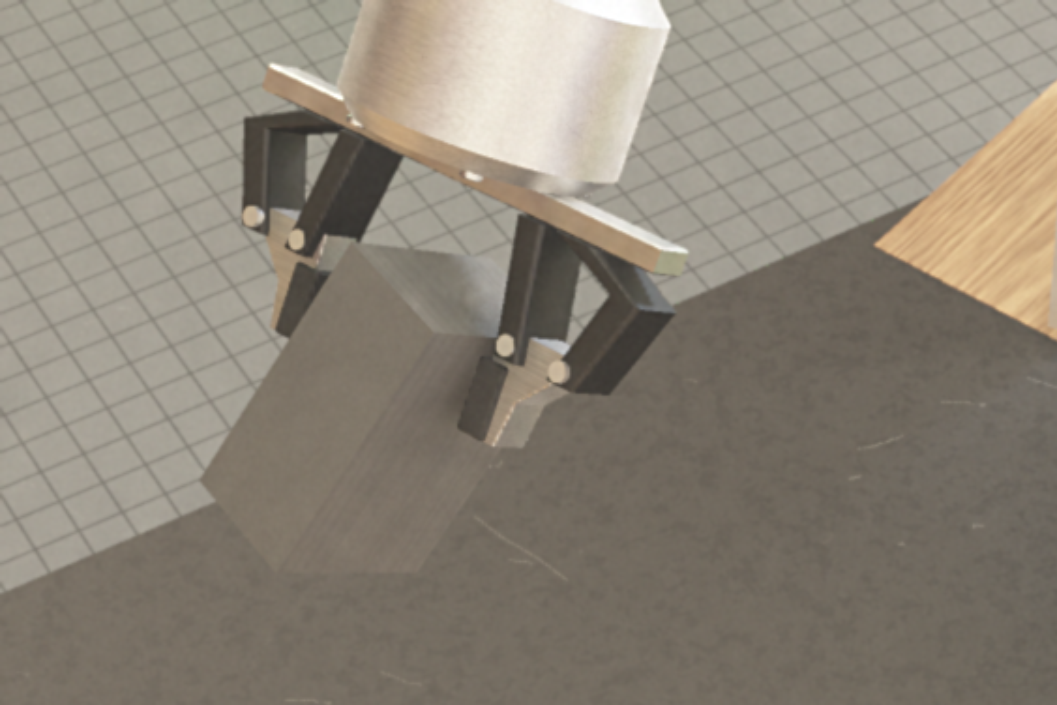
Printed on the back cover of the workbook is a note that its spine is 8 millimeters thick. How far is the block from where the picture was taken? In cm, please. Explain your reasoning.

Physical size ~ 8.3 cm
Opposite edges: (280, 573), (482, 257)
Apparent size = sqrt((482 - 280)**2 + (573 - 257)**2) = 375 px
Focal length ~ 3400 px
Distance from the camera = focal length * physical size / apparent size = 3400 * 8.3 / 375 = 75.3 cm
